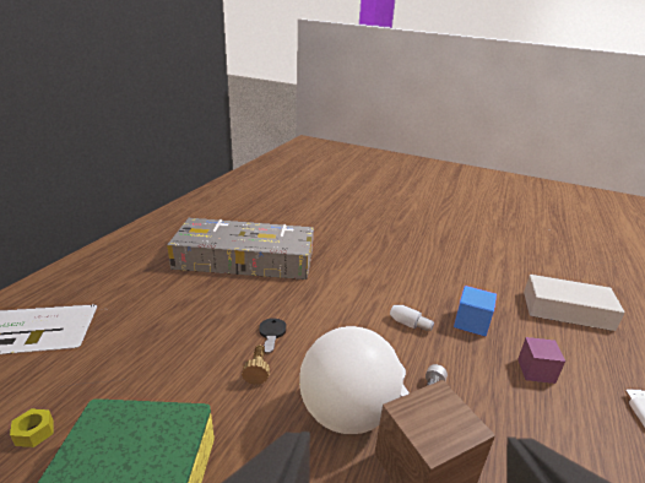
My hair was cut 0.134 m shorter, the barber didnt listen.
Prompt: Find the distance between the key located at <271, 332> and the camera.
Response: 0.363 m

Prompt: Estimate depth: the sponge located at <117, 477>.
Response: 0.221 m

